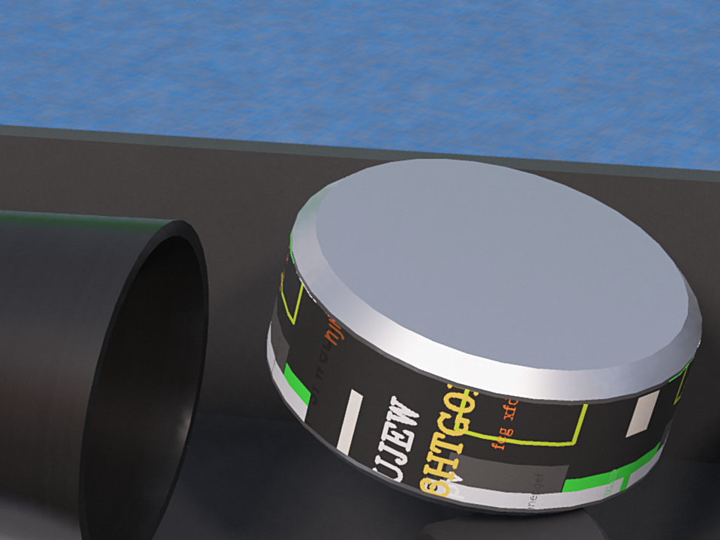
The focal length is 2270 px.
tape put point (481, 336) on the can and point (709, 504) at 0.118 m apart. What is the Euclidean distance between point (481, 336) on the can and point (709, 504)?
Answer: 0.118 m.
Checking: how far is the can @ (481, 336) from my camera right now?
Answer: Approx. 0.428 m.
